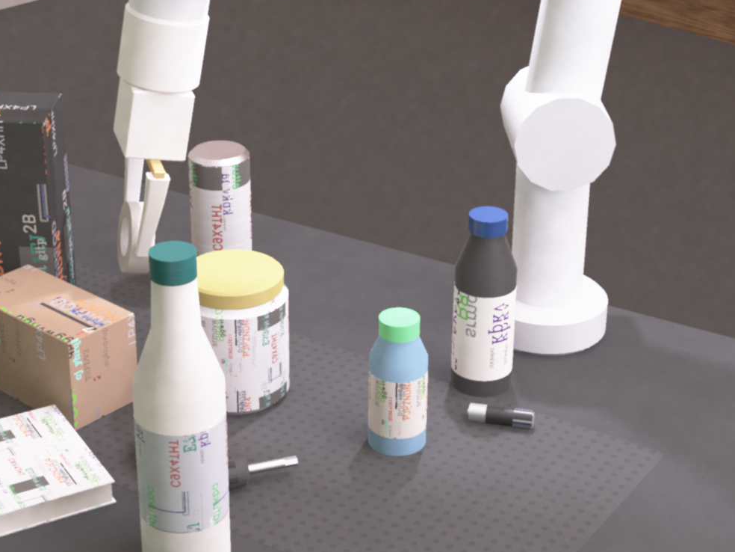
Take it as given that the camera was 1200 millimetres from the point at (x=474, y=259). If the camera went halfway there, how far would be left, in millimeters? 600 millimetres.
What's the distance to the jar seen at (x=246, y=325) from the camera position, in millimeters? Roughly 1178 millimetres.
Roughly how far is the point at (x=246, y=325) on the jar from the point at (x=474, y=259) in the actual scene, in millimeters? Roughly 171 millimetres.
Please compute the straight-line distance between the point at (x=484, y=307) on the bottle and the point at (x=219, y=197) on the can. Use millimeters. Roughly 254 millimetres.
